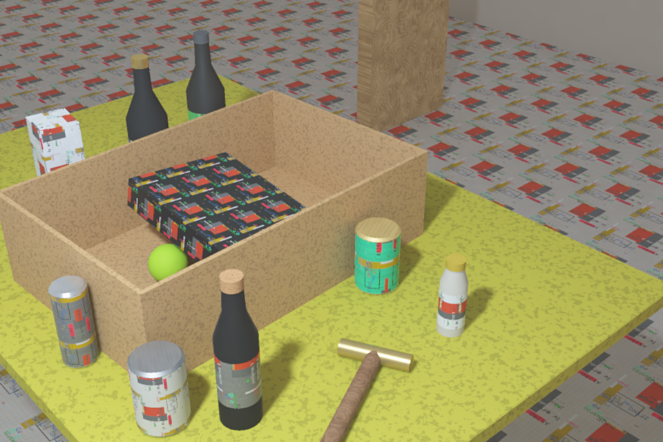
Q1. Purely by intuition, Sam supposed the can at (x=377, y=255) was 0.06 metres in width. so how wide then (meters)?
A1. 0.07 metres

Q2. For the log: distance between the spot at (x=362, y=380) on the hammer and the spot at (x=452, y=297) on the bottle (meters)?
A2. 0.2 metres

